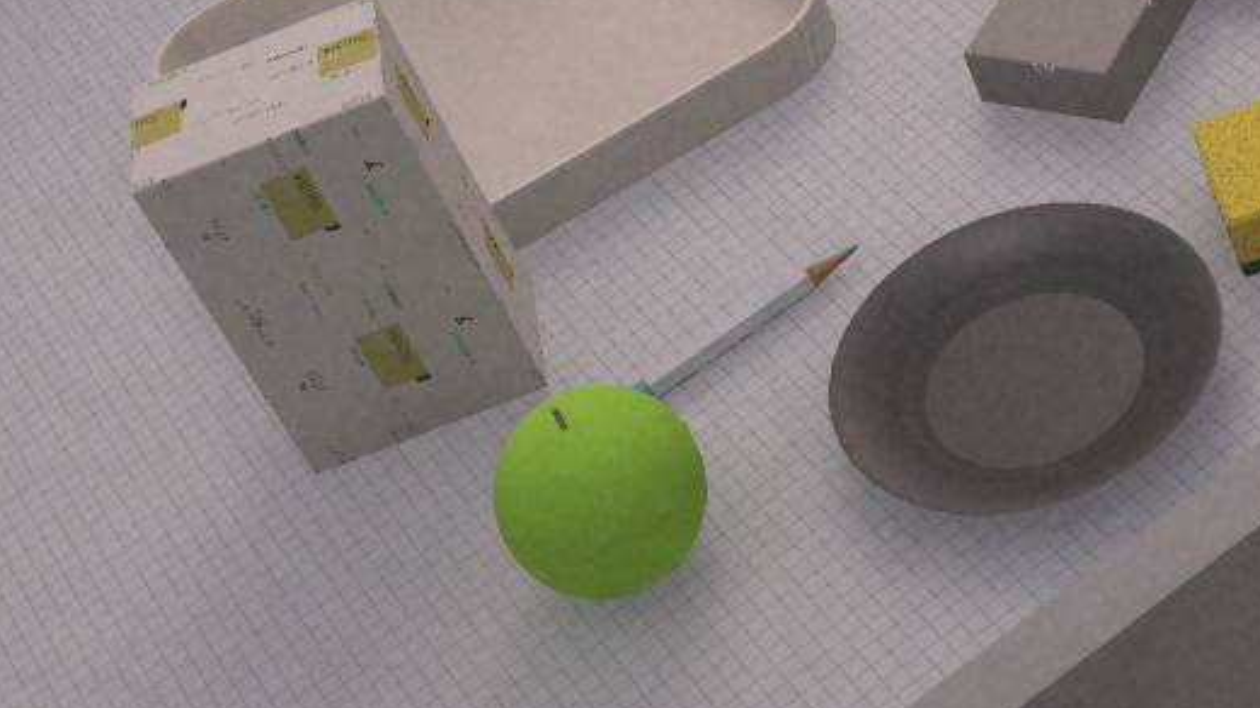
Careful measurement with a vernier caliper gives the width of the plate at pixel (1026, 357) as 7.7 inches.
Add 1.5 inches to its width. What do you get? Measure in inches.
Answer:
9.2 inches
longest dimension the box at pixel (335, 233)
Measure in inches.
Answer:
9 inches
